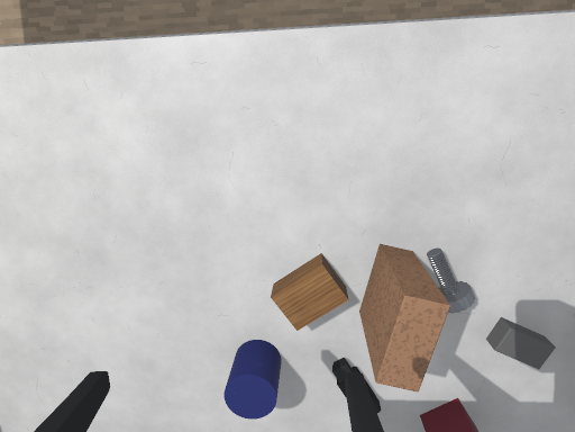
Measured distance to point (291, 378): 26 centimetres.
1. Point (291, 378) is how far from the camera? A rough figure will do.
26 centimetres
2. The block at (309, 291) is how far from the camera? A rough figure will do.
~22 centimetres
